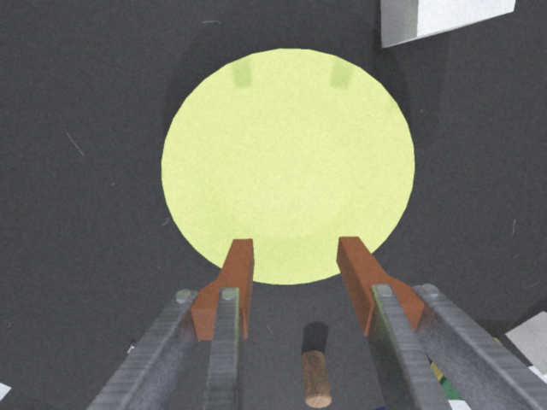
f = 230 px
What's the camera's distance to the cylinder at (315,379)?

24.4 centimeters.

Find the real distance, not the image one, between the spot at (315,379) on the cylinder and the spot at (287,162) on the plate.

23 centimeters.

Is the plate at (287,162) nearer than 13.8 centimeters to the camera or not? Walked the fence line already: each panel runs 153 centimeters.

No.

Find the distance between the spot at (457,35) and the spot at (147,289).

30.7 centimeters.

